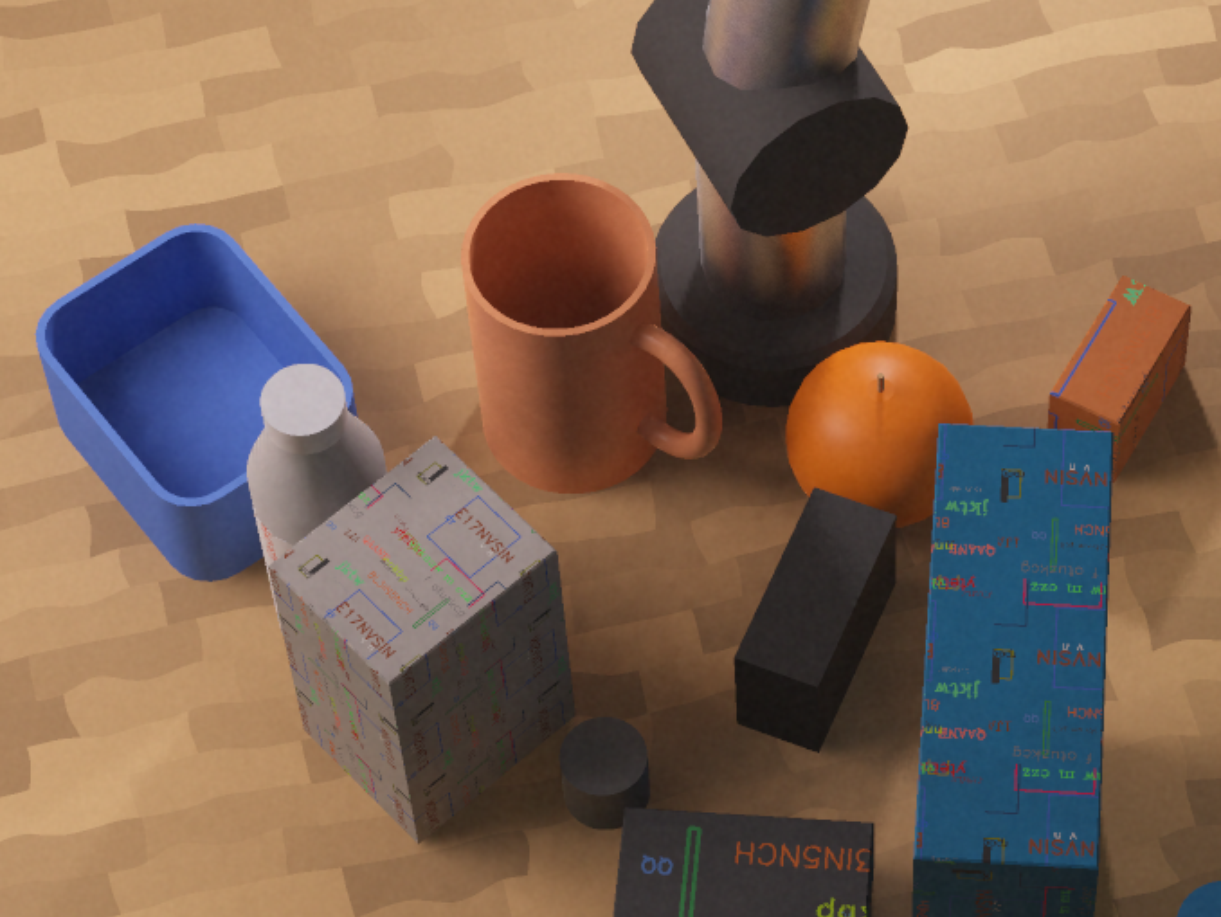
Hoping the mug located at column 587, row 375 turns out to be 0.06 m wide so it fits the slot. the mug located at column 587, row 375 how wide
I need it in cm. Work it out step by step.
Depth ≈ 172.0 cm
Opposite edges: (474, 363), (657, 303)
Span in the image = √((657 − 474)² + (363 − 303)²) = 193 px
Focal length ≈ 4610 px
Actual span = depth × span in the image ÷ focal length = 172.0 × 193 ÷ 4610 = 7.2 cm
